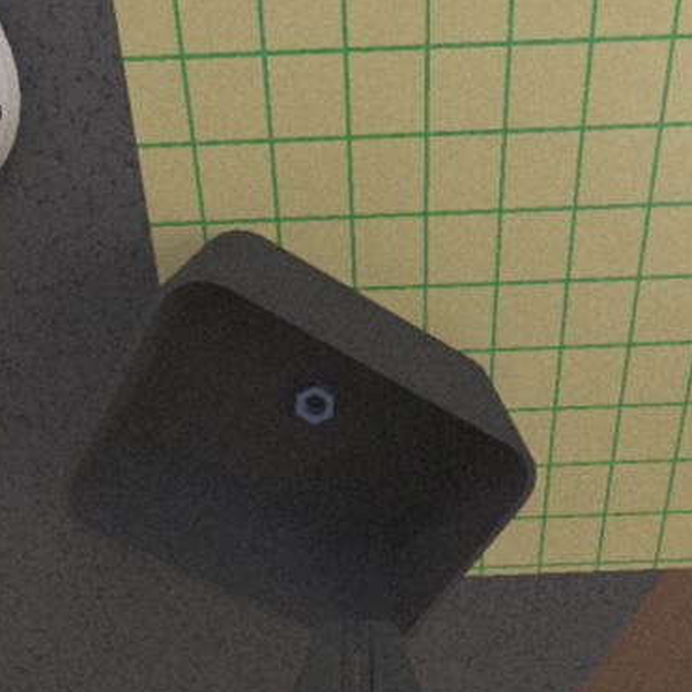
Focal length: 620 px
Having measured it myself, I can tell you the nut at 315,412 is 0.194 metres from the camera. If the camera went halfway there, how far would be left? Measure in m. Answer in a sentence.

Going by the figure you gave, it's 0.097 metres.

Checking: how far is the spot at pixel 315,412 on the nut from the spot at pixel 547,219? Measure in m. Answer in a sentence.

As the crow flies, the spot at pixel 315,412 on the nut to the spot at pixel 547,219 is 0.09 metres.

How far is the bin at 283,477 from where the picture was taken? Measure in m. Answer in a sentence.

The bin at 283,477 sits 0.206 metres from the camera.

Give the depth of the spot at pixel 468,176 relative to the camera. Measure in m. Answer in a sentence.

The distance between the lens and the spot at pixel 468,176 is 0.175 metres.

